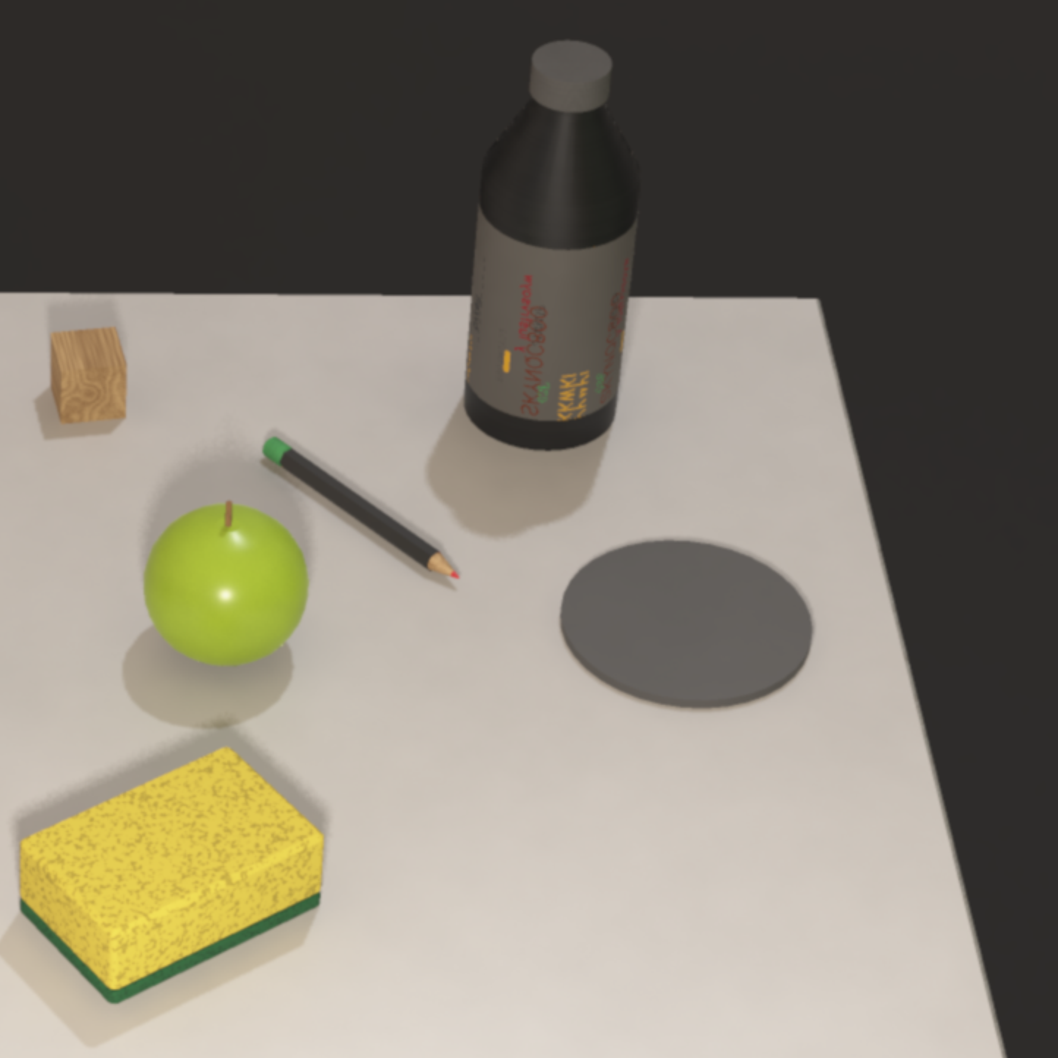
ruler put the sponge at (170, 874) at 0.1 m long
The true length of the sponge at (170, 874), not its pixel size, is 0.1 m.
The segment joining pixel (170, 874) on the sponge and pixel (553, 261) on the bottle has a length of 0.34 m.
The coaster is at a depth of 1.6 m.
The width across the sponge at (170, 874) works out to 0.07 m.
